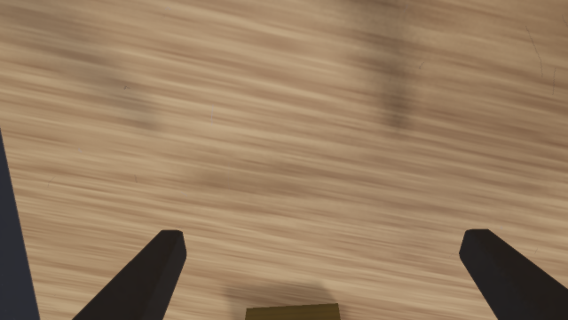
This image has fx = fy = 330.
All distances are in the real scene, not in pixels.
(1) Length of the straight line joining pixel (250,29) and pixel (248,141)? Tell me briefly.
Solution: Around 4.5 centimetres, point to point.
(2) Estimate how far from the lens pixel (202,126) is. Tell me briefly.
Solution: Somewhere near 13.8 centimetres.
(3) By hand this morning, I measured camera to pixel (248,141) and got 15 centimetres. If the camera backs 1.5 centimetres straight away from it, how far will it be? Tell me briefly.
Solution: That comes to 16.5 centimetres.
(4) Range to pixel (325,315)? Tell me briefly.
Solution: The depth is 19.2 centimetres.
